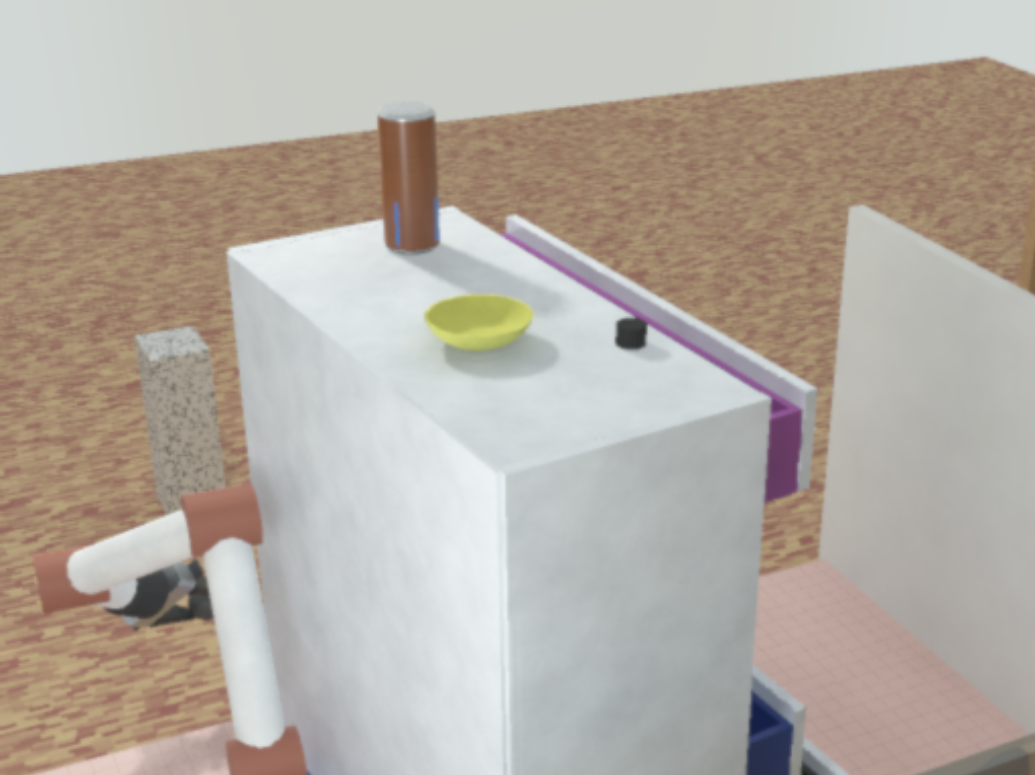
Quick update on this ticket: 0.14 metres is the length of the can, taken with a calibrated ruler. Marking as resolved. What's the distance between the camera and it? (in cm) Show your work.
Real size ≈ 14.0 cm, as given
Edges: (405, 102), (411, 254)
Size in the image = √((411 - 405)² + (254 - 102)²) = 152 px
Focal length ≈ 1600 px
Depth = focal length · real size / size in the image = 1600 · 14.0 / 152 = 147.4 cm
